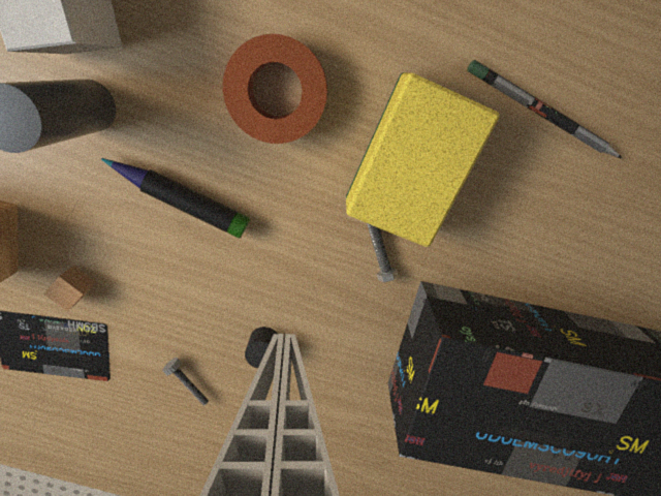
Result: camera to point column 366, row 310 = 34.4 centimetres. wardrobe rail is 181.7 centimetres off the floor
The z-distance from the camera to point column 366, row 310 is 34.4 centimetres.
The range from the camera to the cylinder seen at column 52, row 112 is 22.8 centimetres.
